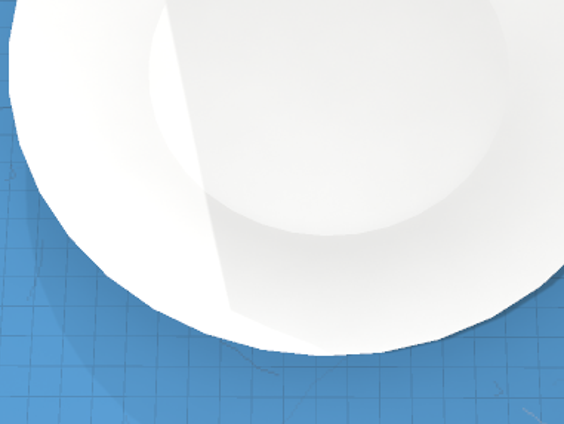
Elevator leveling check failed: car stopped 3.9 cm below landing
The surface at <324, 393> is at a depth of 67 cm.
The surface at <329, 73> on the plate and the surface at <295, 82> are 1.1 cm apart.
